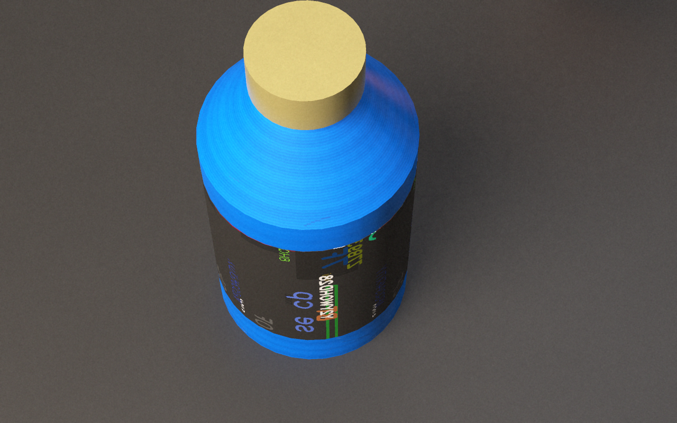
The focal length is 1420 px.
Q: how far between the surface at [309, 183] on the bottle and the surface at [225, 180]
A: Approximately 0.9in
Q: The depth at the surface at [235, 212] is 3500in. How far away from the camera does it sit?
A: I think there's been a mix-up: it looks like 14.6in, not 3500in.
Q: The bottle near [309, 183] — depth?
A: Approximately 14.2in
